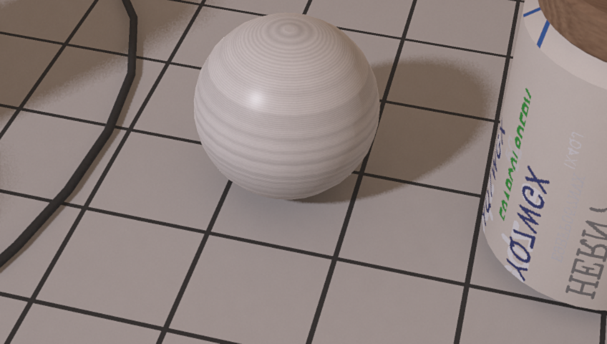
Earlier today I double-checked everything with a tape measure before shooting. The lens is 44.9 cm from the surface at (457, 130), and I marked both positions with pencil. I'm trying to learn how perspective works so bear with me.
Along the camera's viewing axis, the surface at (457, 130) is 44.9 cm out.
